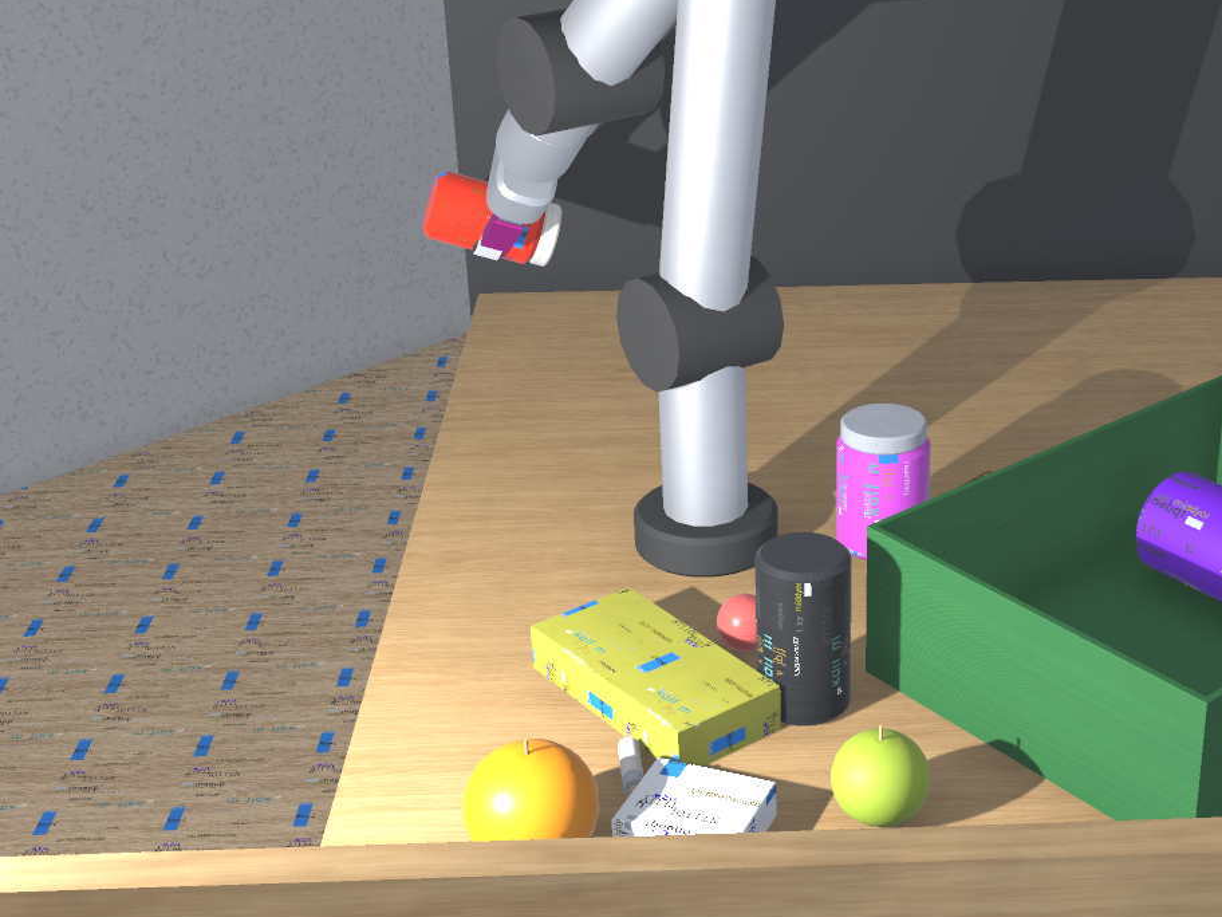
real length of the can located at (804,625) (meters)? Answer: 0.13 meters
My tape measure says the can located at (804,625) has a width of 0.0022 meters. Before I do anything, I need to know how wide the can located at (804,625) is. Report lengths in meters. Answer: 0.0022 meters can't be right. It looks like about 0.06 meters.
